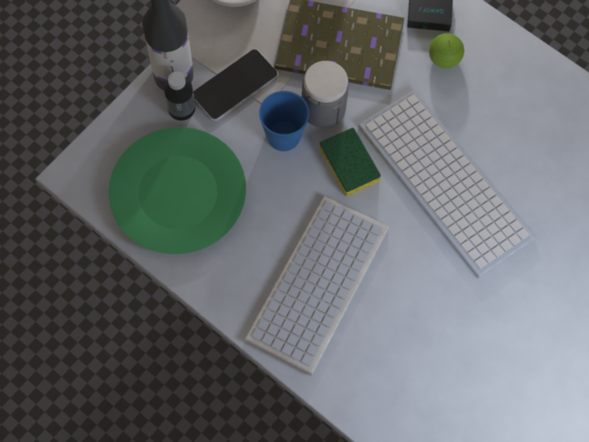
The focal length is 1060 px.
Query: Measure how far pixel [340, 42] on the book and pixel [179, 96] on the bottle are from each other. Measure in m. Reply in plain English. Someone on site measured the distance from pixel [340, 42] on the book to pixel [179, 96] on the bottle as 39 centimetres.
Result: The vector from pixel [340, 42] on the book to pixel [179, 96] on the bottle has a length of 0.39m.
